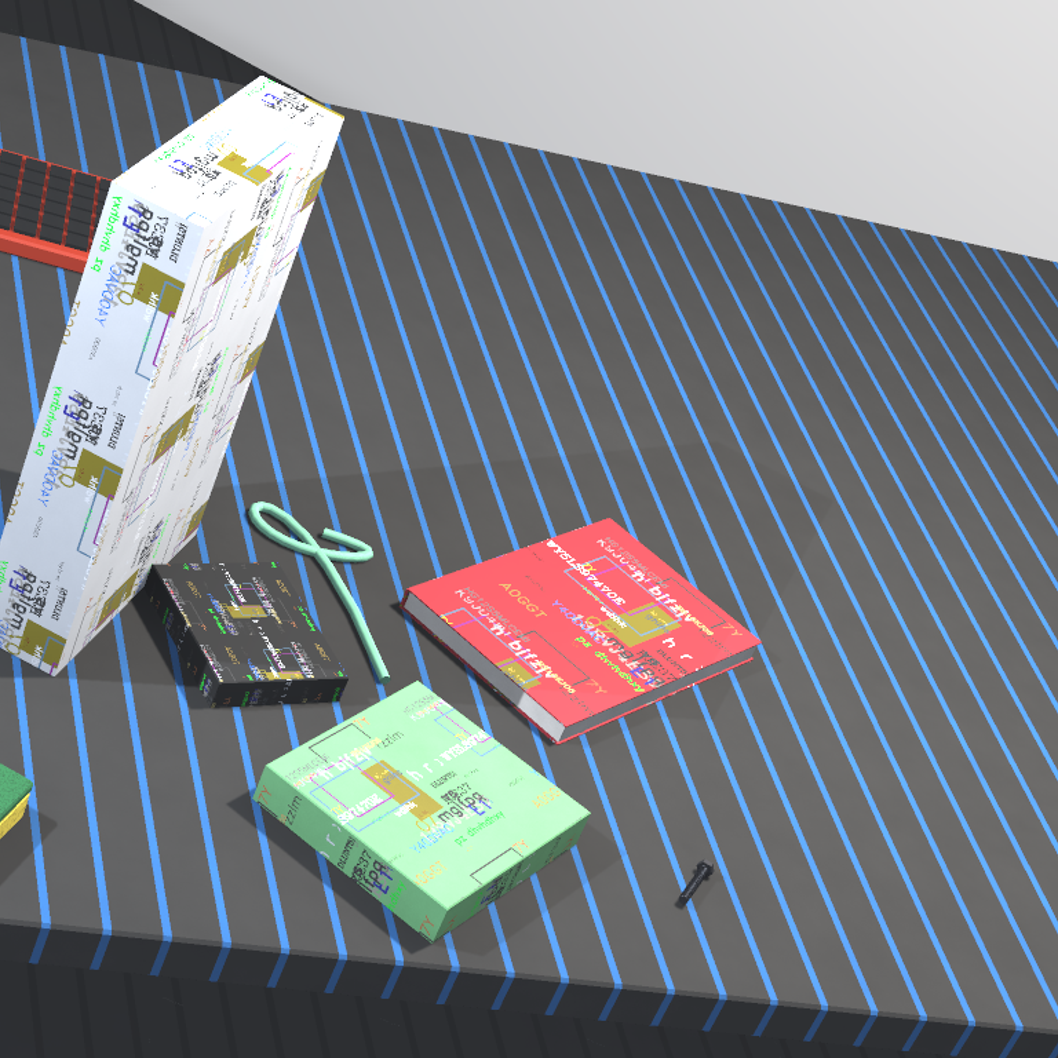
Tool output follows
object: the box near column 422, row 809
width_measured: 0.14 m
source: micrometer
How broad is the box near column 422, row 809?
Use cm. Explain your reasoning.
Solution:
Physical size = 14.0 cm, as given
Answer: 14.0 cm
